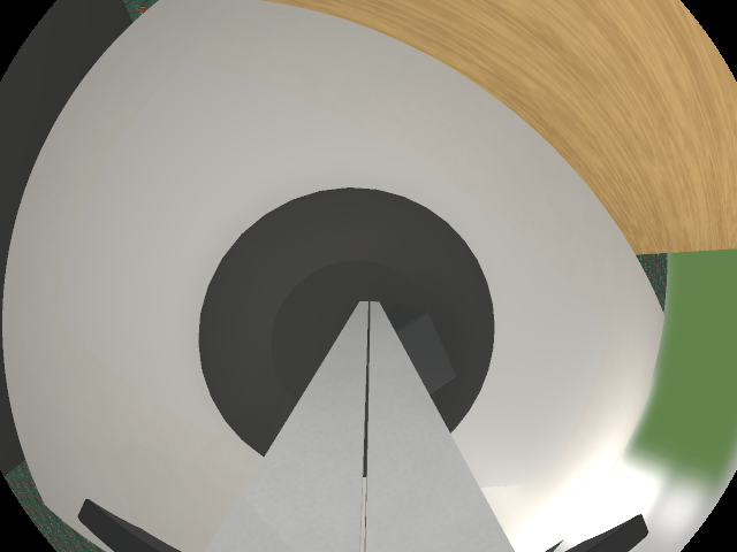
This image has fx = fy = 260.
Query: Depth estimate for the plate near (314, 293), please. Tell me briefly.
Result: 16.1 centimeters from the camera.
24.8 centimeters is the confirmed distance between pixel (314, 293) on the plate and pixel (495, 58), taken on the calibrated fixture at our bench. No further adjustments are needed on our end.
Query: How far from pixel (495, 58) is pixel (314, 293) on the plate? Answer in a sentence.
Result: It's 24.8 centimeters, as stated.
